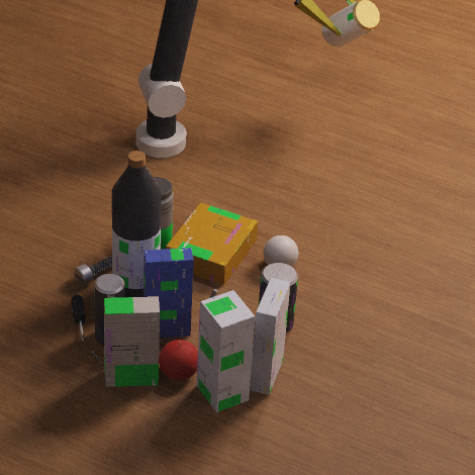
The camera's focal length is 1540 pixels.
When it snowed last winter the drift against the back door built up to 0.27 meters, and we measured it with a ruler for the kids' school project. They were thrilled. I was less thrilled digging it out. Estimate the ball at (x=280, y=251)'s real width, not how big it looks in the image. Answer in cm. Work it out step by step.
Depth ~ 287.4 cm
Endpoints: (264, 249), (297, 251)
Size in pixels = sqrt((297 - 264)**2 + (251 - 249)**2) = 33 px
Physical size = depth * size in pixels / focal length = 287.4 * 33 / 1540 = 6.2 cm
